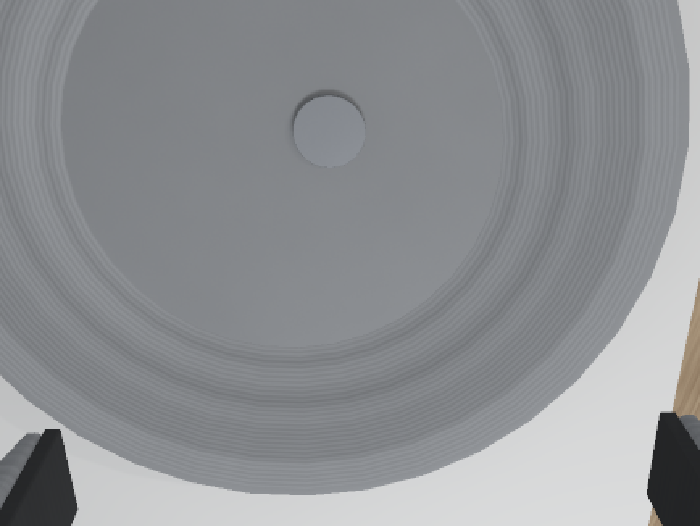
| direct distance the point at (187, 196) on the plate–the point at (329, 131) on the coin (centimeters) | 5.5 |
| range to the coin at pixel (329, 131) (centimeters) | 26.4 |
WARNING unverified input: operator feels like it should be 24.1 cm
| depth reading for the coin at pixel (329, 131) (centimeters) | 26.4 |
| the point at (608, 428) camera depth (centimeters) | 31.1 |
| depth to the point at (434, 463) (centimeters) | 29.5 |
